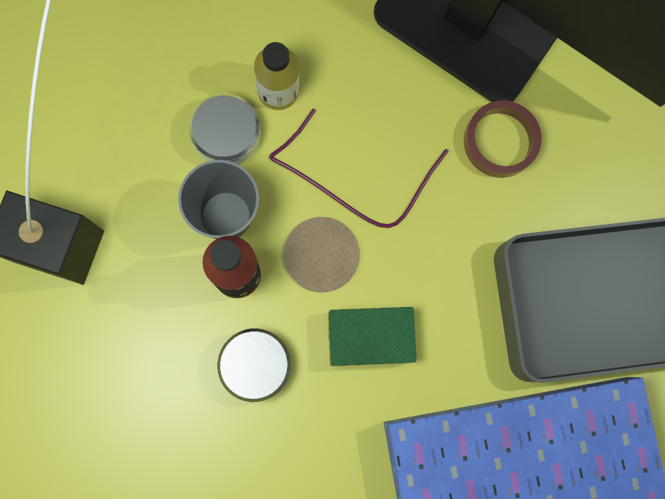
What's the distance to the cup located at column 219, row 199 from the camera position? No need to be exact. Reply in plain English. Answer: Approximately 0.98 metres.
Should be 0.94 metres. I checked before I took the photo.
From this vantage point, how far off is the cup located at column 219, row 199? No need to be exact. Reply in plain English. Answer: It's 0.94 metres away.
